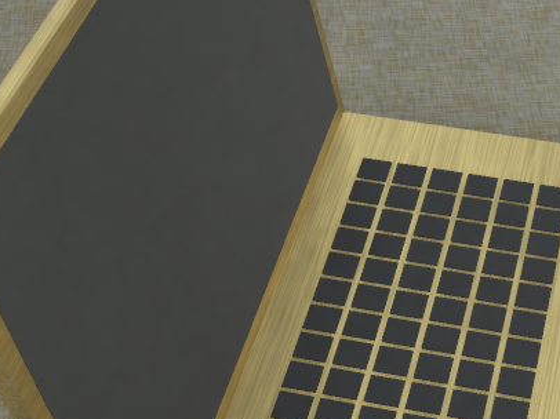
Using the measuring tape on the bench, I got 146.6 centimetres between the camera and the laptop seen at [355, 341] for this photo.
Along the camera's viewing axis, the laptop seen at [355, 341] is 146.6 centimetres out.
